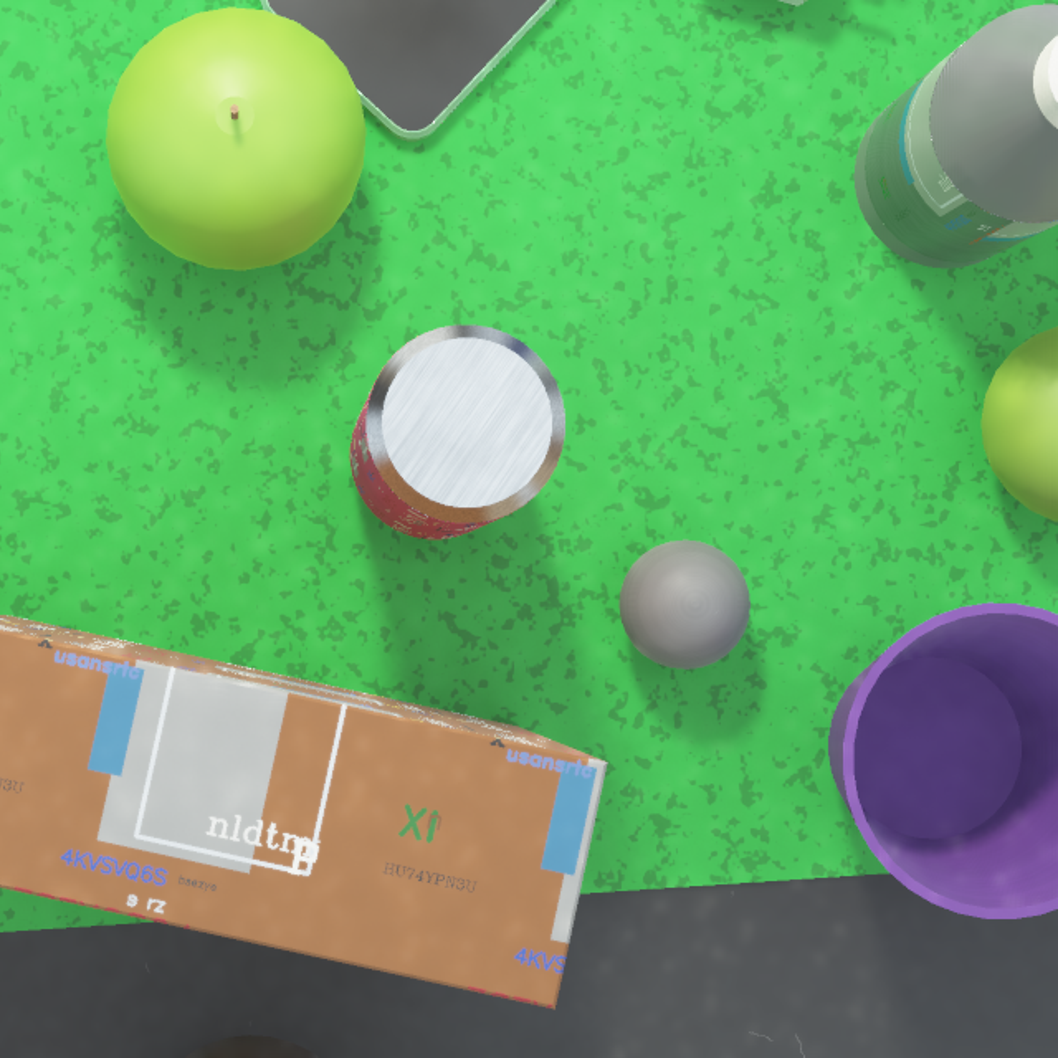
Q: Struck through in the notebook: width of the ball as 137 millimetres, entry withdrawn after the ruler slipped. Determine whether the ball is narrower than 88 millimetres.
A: yes
